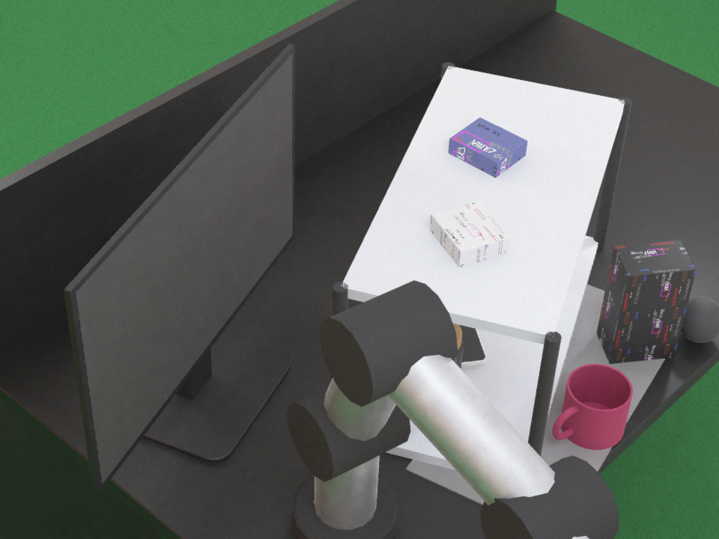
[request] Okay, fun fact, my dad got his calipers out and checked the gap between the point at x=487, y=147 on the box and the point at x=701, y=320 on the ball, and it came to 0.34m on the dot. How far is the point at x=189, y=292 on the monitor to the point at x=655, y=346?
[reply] 0.56m
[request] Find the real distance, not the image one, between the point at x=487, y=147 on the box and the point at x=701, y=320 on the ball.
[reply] 0.34m
